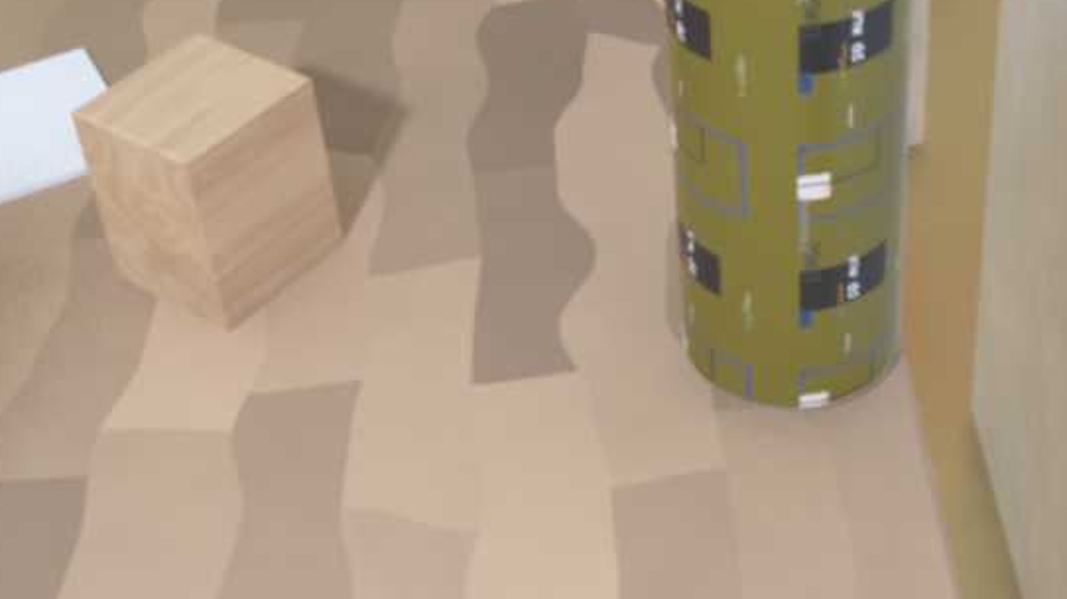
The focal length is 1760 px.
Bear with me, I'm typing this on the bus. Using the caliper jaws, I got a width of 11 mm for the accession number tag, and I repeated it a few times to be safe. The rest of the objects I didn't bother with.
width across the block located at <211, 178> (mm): 57
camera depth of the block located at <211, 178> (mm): 418
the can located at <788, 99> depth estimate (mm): 359
